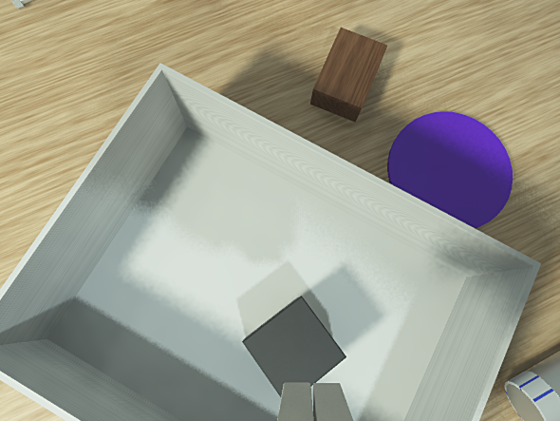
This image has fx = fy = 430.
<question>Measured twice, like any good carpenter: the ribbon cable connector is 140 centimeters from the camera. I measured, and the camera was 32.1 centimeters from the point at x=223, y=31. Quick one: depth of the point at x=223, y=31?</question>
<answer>32.1 centimeters</answer>
